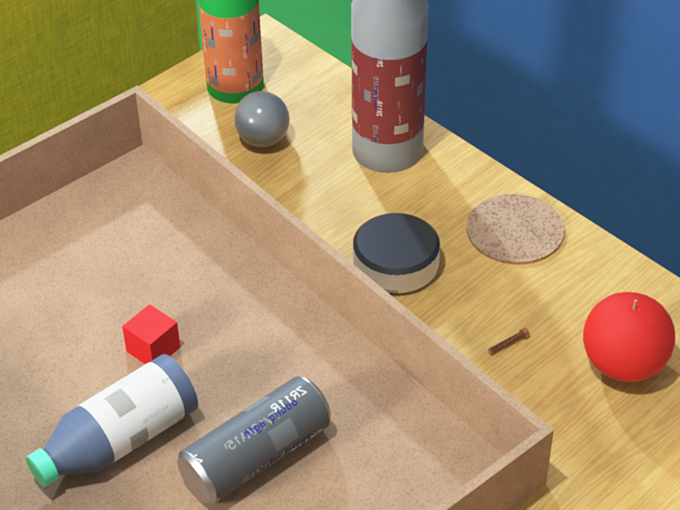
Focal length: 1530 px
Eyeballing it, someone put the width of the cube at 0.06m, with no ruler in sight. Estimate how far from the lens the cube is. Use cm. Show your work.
Physical size ≈ 5.3 cm
Endpoints: (130, 354), (172, 319)
Size in the image = √((172 - 130)² + (354 - 319)²) = 55 px
Depth = focal length · physical size / size in the image = 1530 · 5.3 / 55 = 147.4 cm
